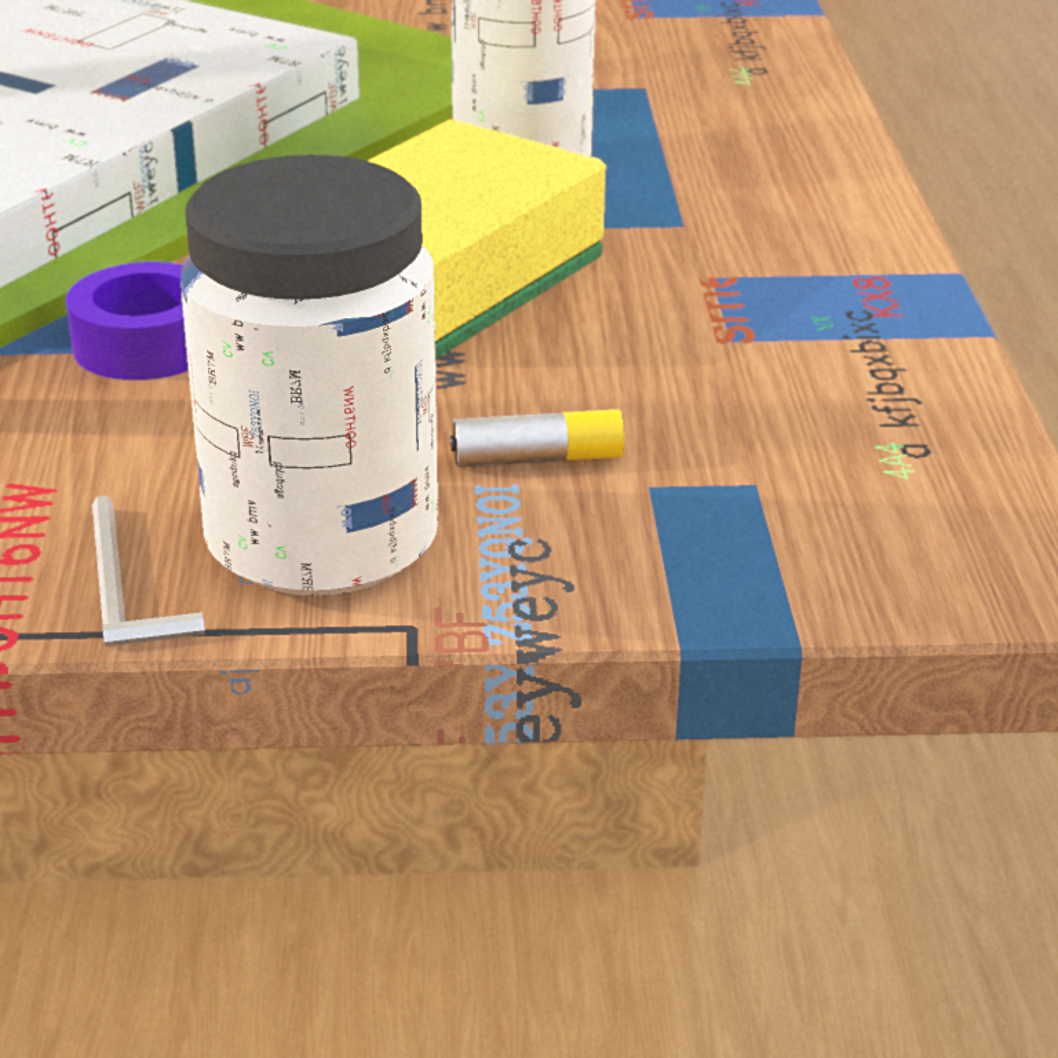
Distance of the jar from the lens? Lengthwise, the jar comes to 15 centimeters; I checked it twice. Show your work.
Real span = 15.0 cm, as given
Endpoints: (304, 154), (313, 594)
Span in pixels = √((313 - 304)² + (594 - 154)²) = 440 px
Focal length ≈ 2020 px
Depth = focal length · real span / span in pixels = 2020 · 15.0 / 440 = 68.9 cm
